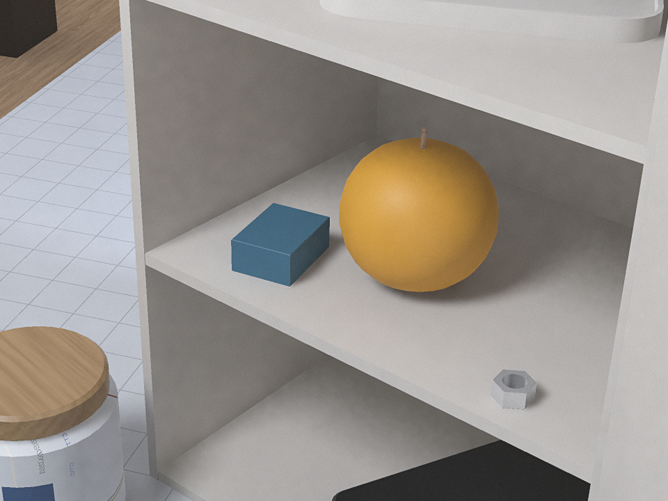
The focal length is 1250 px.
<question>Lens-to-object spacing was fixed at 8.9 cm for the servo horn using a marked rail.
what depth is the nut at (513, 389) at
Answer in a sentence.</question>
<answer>The nut at (513, 389) is at a depth of 51.6 cm.</answer>
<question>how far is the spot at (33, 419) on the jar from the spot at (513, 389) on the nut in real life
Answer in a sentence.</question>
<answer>The Euclidean distance from the spot at (513, 389) on the nut to the spot at (33, 419) on the jar measures 23.1 cm.</answer>
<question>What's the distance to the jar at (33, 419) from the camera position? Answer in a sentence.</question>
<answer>The z-distance from the camera to the jar at (33, 419) is 59.2 cm.</answer>
